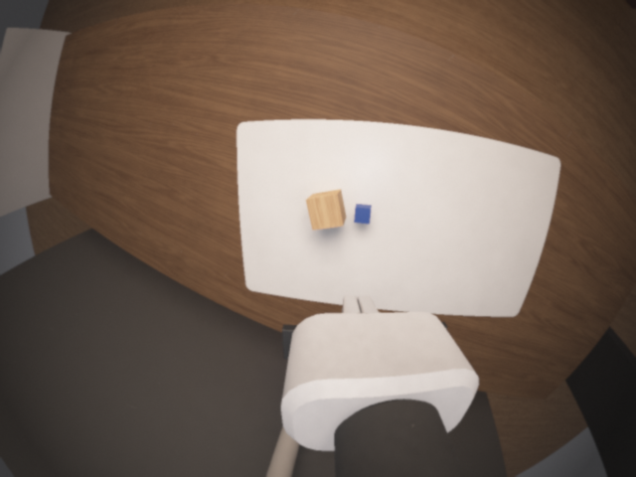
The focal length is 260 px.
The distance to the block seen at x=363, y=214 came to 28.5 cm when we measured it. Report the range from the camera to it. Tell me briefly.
The depth is 28.5 cm.
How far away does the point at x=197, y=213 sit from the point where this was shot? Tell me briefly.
Depth: 35.2 cm.
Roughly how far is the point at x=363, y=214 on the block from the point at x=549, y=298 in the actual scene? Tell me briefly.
It comes to 33.8 cm.
